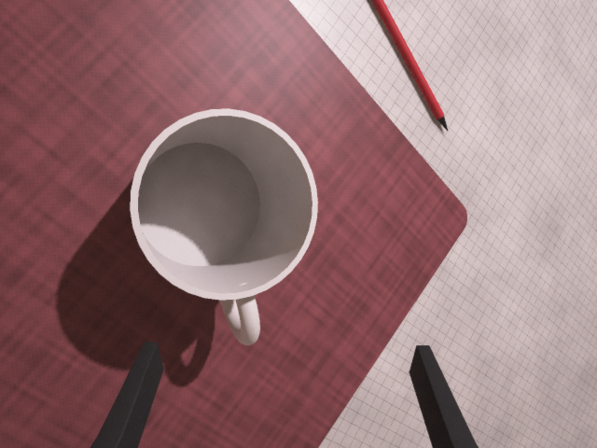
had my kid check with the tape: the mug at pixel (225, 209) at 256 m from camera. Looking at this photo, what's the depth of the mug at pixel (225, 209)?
Roughly 256 millimeters. The 256 m figure must have the wrong number or unit.
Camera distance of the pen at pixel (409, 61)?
approx. 308 millimeters
